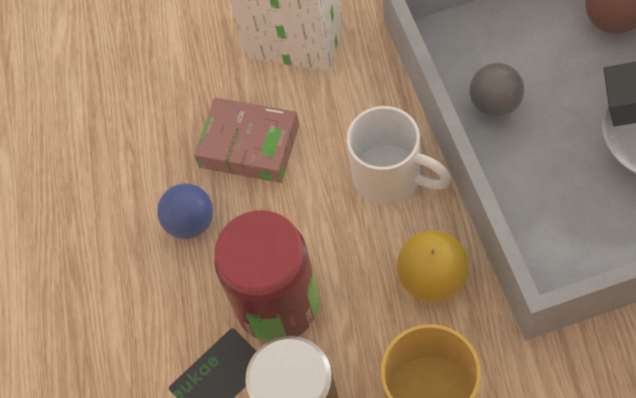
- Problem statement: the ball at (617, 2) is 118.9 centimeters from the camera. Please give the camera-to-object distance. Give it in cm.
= 118.9
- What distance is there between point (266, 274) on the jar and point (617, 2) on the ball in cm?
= 51.7
